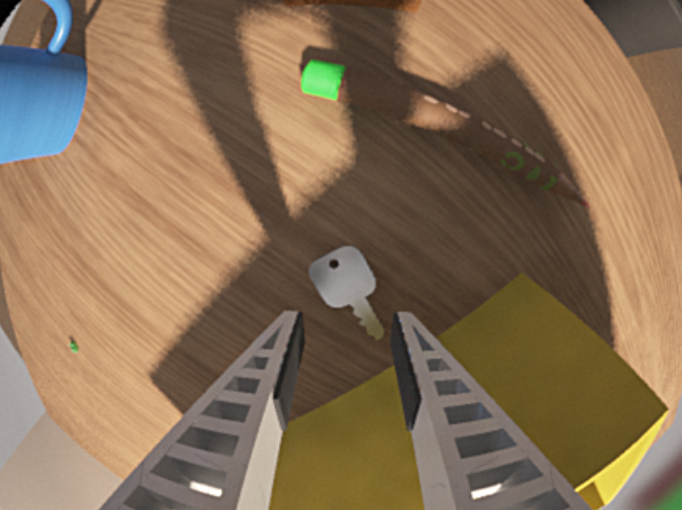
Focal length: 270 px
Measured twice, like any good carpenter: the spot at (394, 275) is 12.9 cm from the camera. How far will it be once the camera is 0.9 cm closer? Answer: 12 cm.
